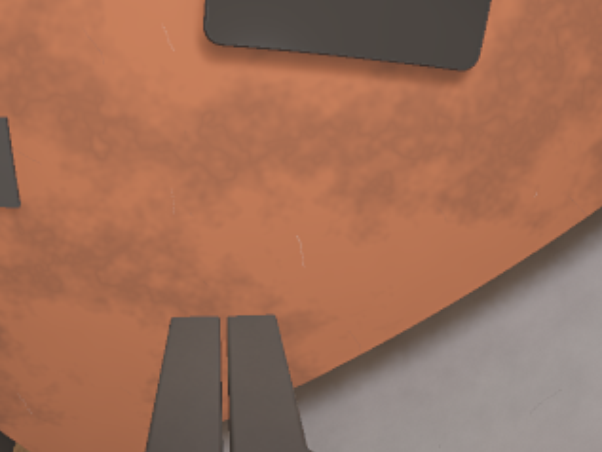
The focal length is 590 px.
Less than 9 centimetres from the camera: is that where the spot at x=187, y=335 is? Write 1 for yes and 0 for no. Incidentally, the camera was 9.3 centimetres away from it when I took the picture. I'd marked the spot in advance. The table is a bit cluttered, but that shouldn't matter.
0
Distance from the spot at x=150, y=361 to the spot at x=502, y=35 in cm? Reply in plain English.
It comes to 32.6 centimetres.
